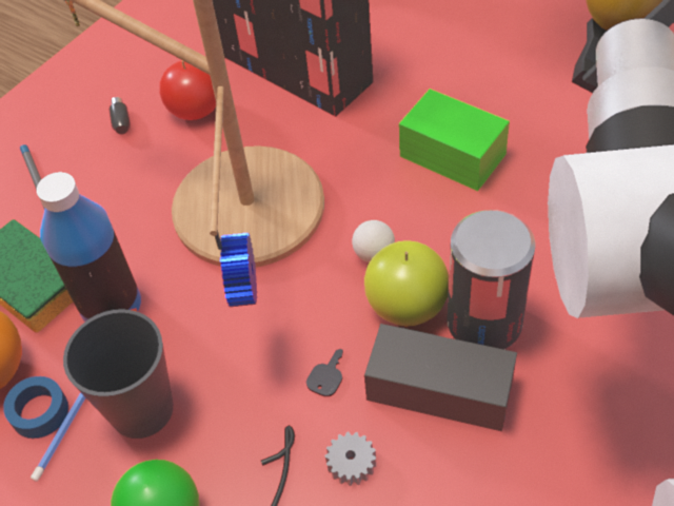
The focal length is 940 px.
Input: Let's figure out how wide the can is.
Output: Maybe 63 millimeters.
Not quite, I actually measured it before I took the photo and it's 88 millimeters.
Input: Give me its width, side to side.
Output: 88 millimeters, going by the figure you gave.
